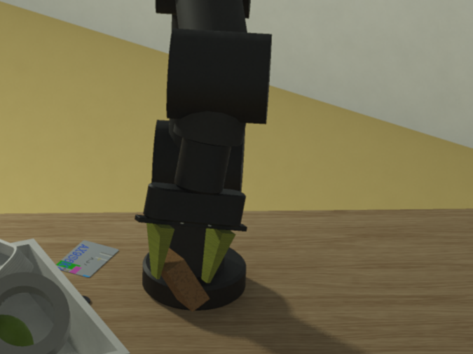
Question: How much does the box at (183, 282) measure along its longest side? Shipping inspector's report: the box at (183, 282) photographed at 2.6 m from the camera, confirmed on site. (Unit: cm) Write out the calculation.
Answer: Distance from the camera ≈ 260.0 cm, as given
Edges: (166, 257), (198, 306)
Size in pixels = √((198 − 166)² + (306 − 257)²) = 59 px
Focal length ≈ 2290 px
True size = distance from the camera × size in pixels / focal length = 260.0 × 59 / 2290 = 6.7 cm
